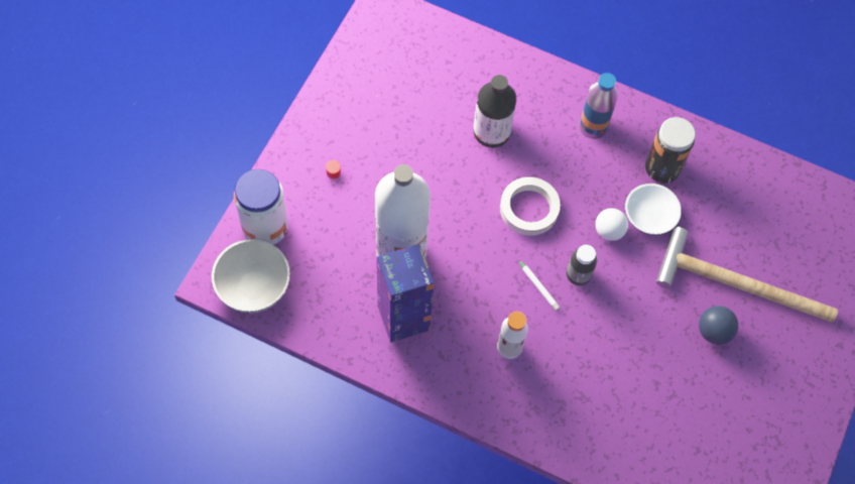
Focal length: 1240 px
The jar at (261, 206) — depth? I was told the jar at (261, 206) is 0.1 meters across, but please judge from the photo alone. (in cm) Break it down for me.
Actual size ≈ 7.9 cm
Opposite edges: (238, 212), (284, 202)
Size in the image = √((284 − 238)² + (212 − 202)²) = 47 px
Depth = focal length × actual size ÷ size in the image = 1240 × 7.9 ÷ 47 = 208.4 cm
